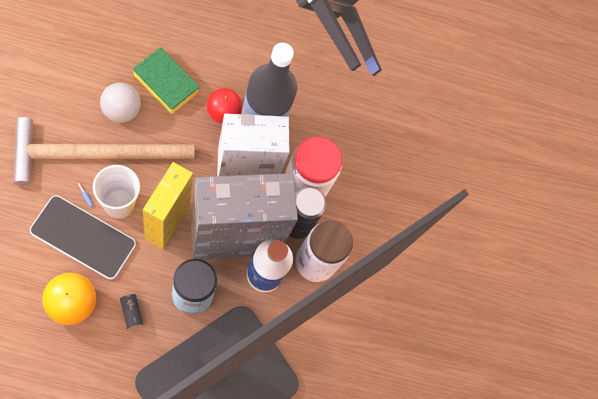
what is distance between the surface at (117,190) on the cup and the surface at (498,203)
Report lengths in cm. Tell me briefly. 67 cm
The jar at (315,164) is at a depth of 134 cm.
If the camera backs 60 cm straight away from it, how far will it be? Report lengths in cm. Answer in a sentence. That comes to 194 cm.
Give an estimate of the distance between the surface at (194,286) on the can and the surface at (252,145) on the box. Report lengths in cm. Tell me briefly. 23 cm
